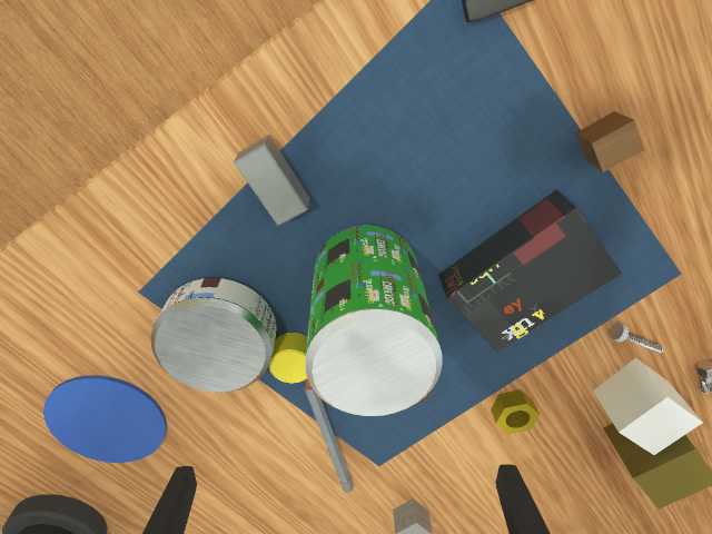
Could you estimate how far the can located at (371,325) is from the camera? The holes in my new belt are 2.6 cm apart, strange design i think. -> Around 24.7 cm
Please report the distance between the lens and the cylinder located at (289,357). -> Around 36.6 cm
